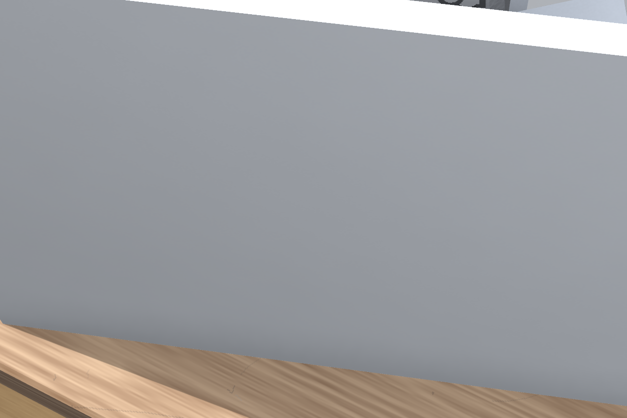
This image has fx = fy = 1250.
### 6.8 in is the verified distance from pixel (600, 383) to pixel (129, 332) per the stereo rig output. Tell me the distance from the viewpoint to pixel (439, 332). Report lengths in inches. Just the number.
16.5

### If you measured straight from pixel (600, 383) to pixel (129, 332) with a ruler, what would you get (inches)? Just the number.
6.8

